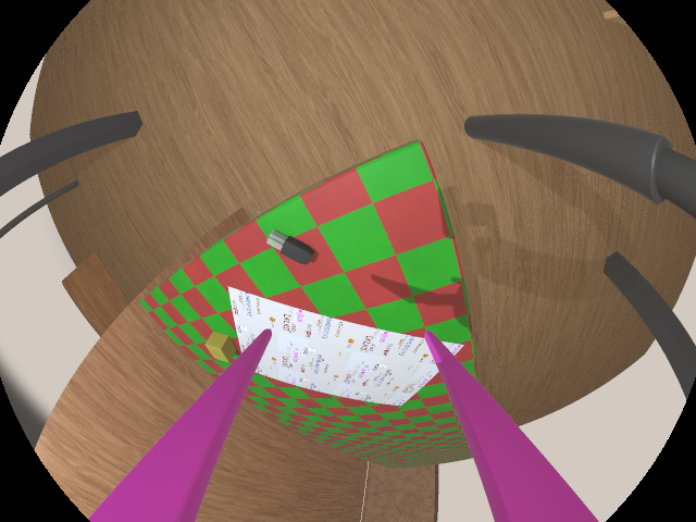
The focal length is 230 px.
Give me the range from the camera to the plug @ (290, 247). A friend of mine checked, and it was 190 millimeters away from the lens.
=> 190 millimeters
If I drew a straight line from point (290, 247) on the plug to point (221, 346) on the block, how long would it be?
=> about 220 millimeters
